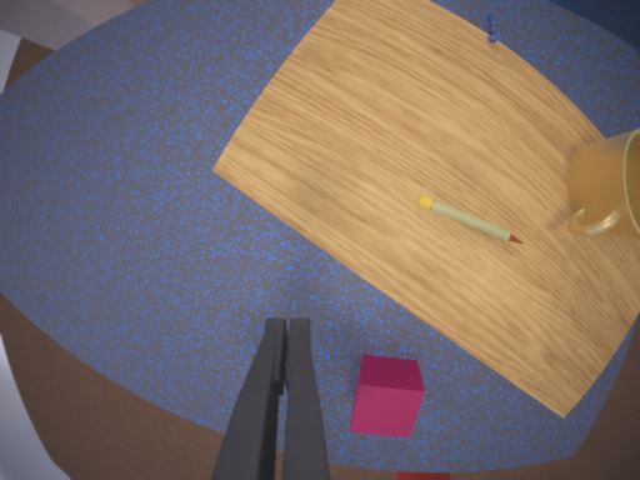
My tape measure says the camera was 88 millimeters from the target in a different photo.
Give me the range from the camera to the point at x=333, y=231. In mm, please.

Approximately 245 millimeters

